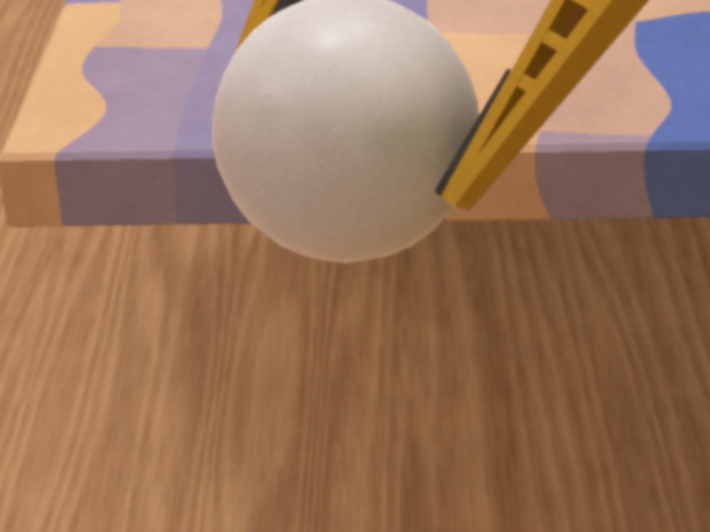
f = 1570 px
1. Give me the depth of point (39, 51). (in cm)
Approximately 219.2 cm
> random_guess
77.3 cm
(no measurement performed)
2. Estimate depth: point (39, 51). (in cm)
Approximately 219.2 cm
